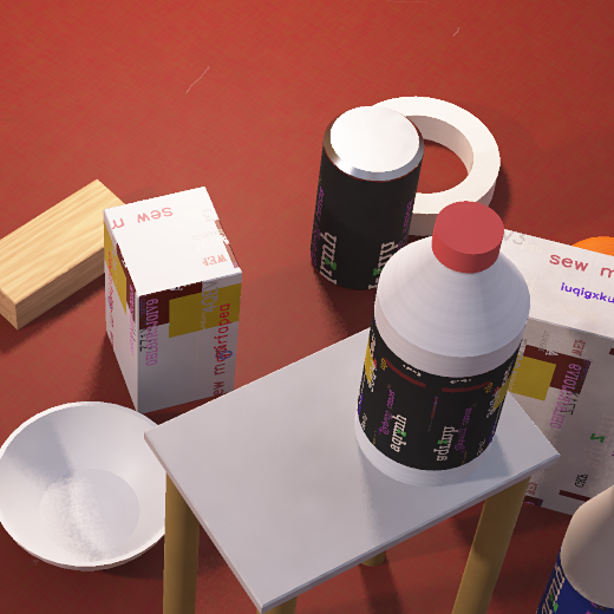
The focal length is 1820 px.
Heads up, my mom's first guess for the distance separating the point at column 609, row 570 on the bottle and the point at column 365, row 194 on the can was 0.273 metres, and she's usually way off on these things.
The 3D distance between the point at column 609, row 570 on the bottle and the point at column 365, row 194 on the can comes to 0.324 metres.
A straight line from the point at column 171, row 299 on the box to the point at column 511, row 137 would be 0.374 metres long.
